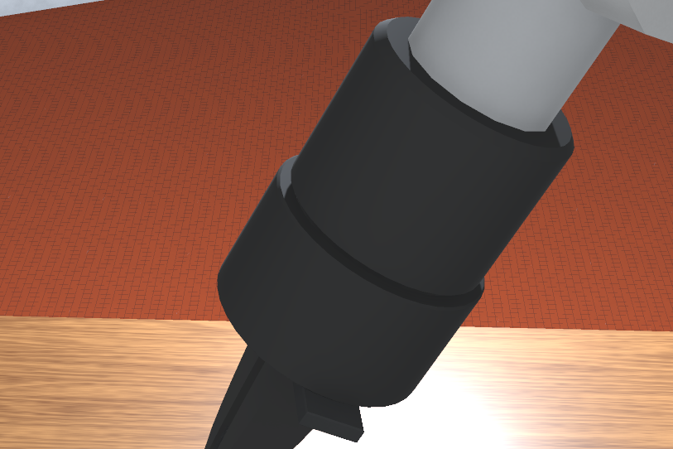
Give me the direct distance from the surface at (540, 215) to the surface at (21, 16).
63.7 inches
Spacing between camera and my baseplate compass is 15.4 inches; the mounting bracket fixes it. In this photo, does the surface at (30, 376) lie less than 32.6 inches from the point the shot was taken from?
no
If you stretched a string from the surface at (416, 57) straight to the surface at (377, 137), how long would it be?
1.1 inches
